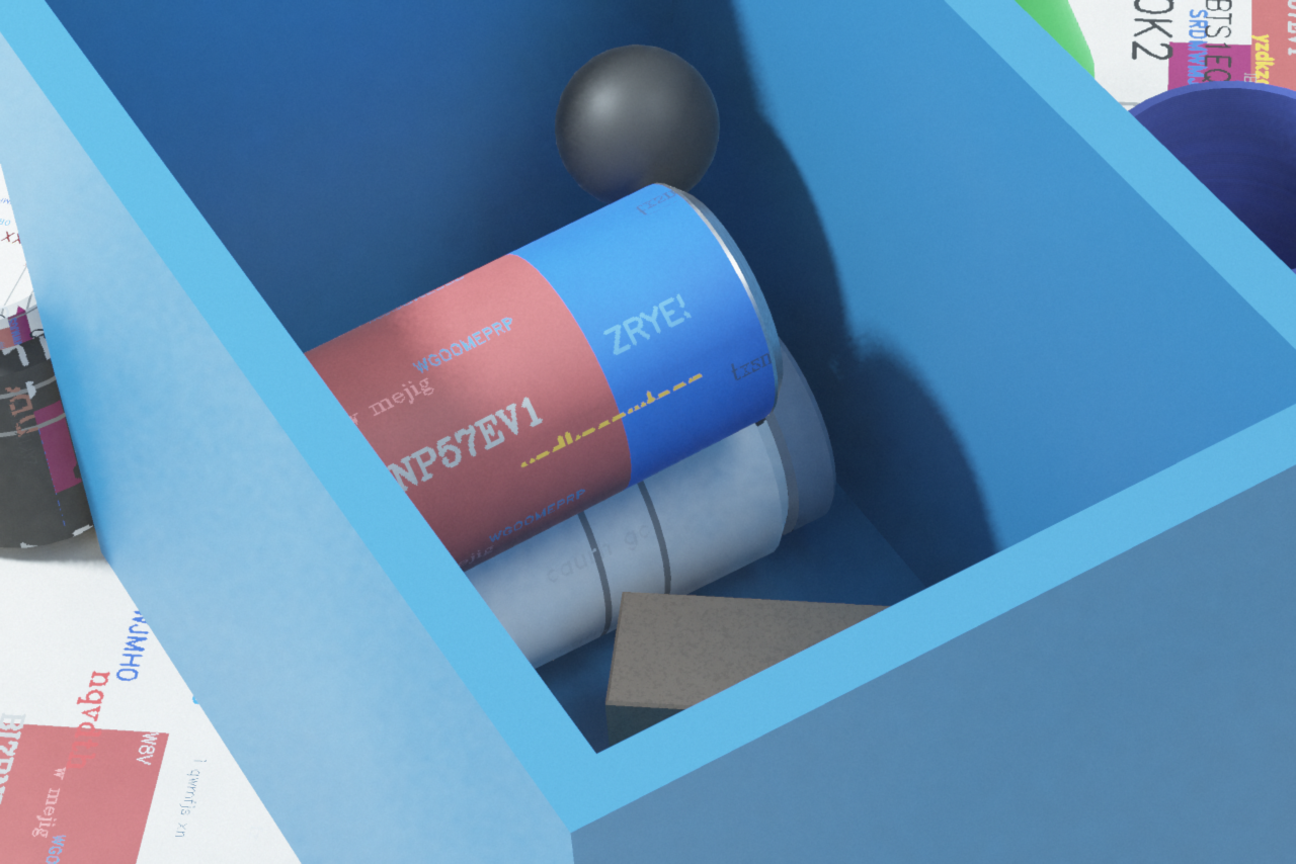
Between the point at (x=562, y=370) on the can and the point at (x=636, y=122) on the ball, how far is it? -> About 8 centimeters.
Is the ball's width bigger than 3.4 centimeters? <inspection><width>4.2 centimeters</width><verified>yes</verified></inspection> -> Yes.
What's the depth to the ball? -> About 89.8 centimeters.
